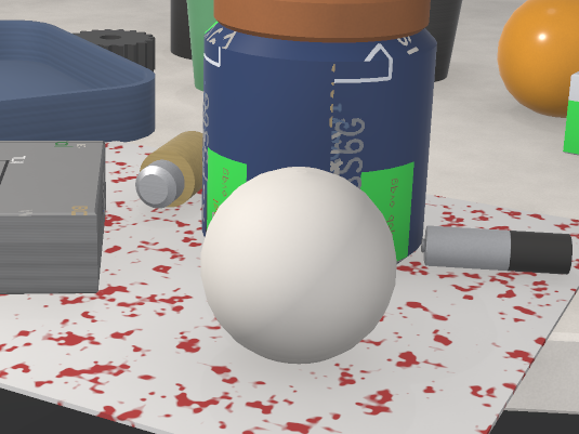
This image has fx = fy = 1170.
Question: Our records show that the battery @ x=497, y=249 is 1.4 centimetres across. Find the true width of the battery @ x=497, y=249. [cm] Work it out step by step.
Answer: Actual span: about 1.4 cm (your figure)
Answer: 1.4 cm
